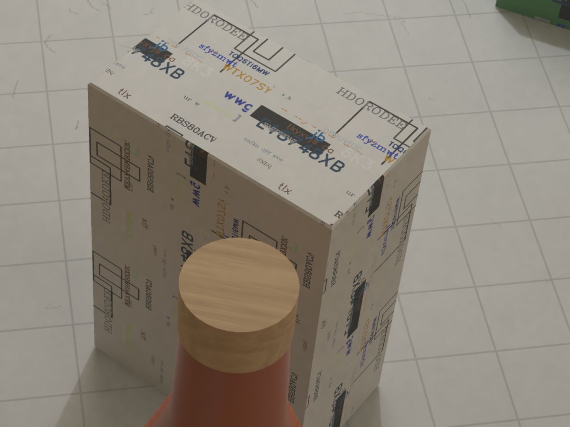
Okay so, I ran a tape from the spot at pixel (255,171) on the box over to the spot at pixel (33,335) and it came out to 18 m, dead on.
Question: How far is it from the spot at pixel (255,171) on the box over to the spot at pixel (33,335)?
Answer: It looks closer to 18cm, so I'd double-check that 18 m.

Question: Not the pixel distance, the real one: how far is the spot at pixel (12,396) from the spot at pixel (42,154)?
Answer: I get 13.5cm.

